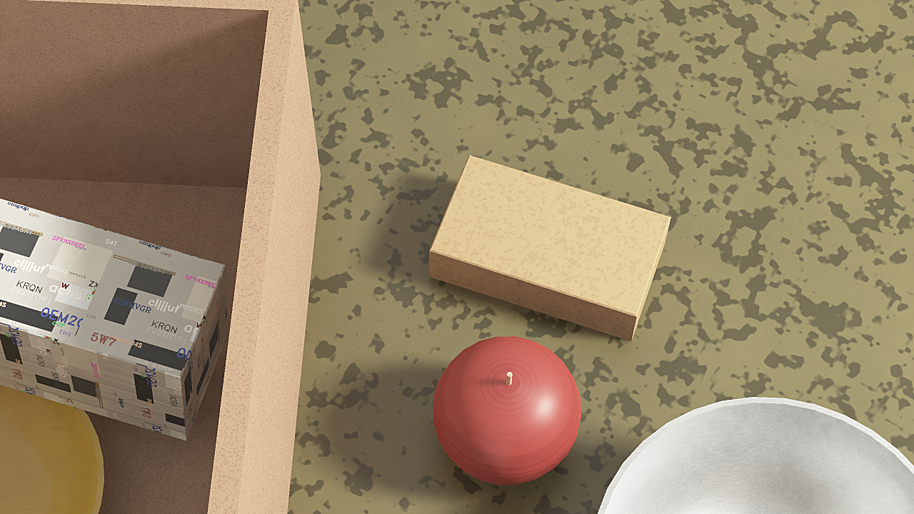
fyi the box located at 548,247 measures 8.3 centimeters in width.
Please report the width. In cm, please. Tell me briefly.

8.3cm wide.

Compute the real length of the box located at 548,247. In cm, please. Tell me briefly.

13.8cm.

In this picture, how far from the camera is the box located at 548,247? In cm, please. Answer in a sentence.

The camera is 108.1cm from the box located at 548,247.

